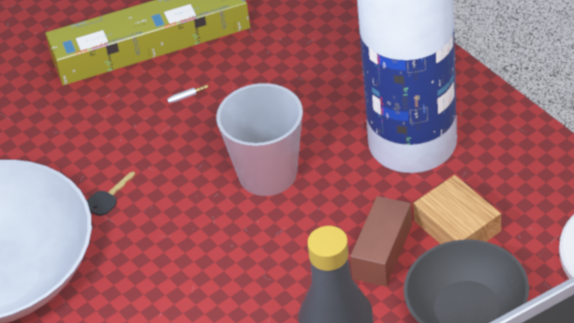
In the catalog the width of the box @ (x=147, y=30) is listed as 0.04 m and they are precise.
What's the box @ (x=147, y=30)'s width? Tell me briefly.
0.04 m
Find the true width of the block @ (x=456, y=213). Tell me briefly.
0.05 m wide.
